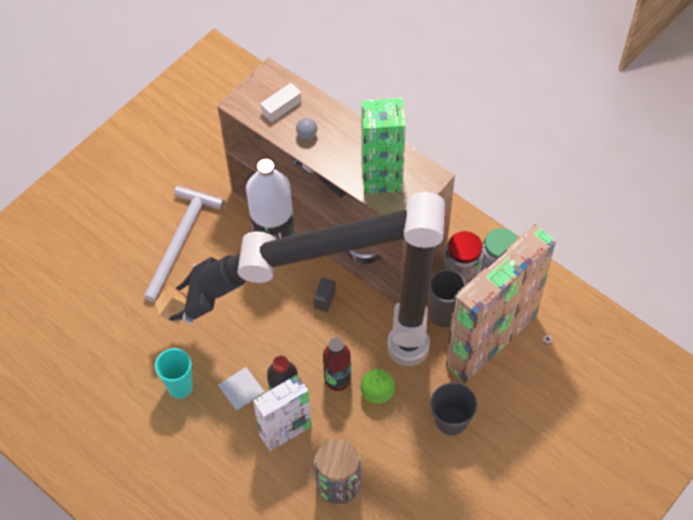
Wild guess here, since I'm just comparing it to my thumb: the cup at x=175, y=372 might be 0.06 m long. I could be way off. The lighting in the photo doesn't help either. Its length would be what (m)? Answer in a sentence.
The span of the cup at x=175, y=372 along its longest direction is 0.11 m.
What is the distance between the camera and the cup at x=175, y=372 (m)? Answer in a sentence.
The distance from the camera to the cup at x=175, y=372 is 2.53 m.
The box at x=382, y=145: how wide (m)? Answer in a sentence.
The box at x=382, y=145 has a width of 0.08 m.
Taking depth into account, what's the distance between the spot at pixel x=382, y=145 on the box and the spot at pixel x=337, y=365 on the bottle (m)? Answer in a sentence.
From the spot at pixel x=382, y=145 on the box to the spot at pixel x=337, y=365 on the bottle it is 0.45 m.
